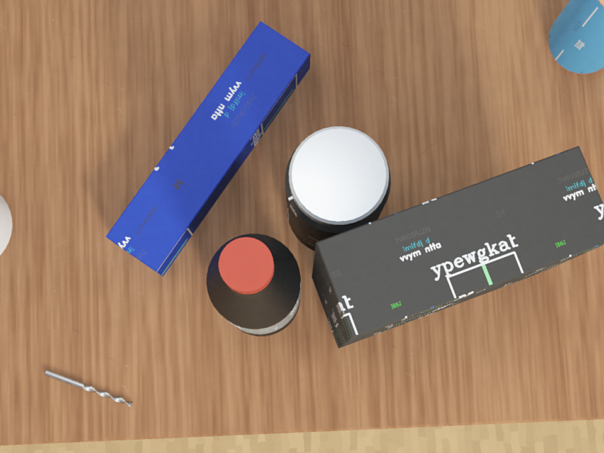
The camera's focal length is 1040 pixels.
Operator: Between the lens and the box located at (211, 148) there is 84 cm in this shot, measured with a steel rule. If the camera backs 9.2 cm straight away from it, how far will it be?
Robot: That would be 93.2 cm.
